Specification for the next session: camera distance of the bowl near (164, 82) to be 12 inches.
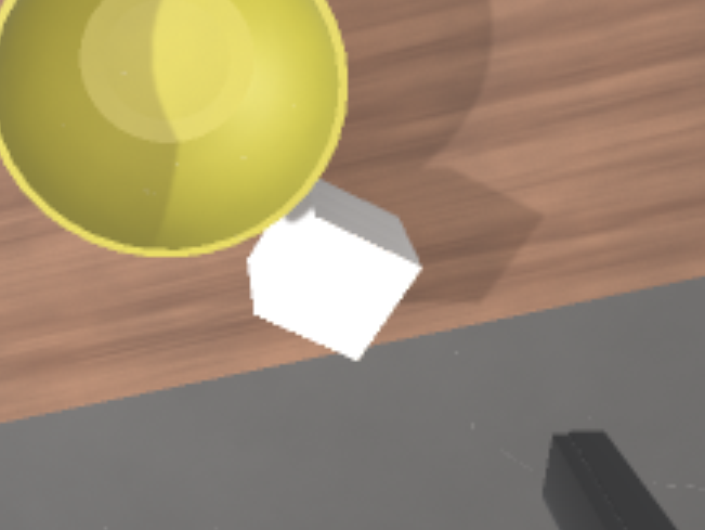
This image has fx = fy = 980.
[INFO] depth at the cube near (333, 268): 13.8 inches.
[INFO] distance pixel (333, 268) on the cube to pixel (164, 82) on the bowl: 3.5 inches.
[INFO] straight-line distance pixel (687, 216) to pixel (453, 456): 5.5 inches.
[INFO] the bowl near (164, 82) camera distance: 13.7 inches.
